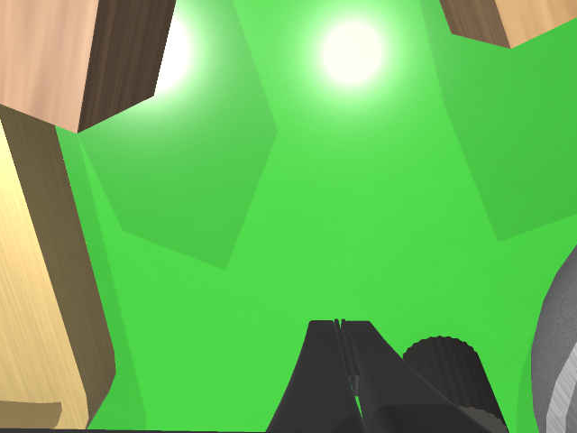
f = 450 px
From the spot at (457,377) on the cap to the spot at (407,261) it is 0.029 m.
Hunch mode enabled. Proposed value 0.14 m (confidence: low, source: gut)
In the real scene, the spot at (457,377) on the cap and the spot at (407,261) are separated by 0.029 m, point to point.
